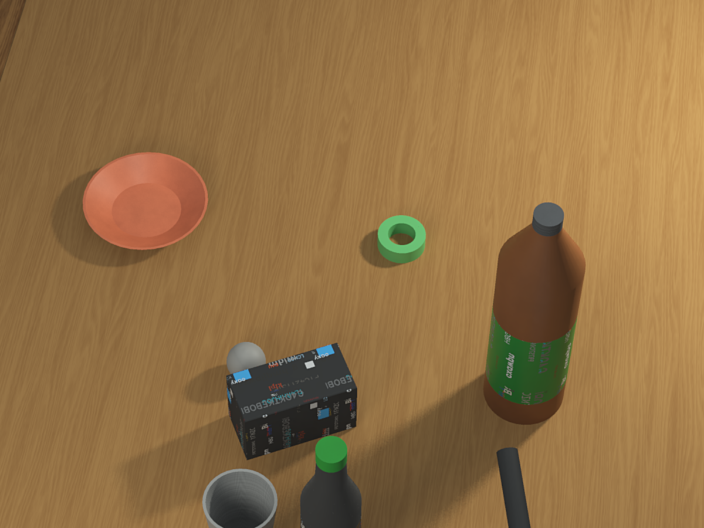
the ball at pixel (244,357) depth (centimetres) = 220
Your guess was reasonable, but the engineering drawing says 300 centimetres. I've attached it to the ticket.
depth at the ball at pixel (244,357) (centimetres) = 300
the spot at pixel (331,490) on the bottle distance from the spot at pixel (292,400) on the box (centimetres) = 28
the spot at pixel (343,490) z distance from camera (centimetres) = 265
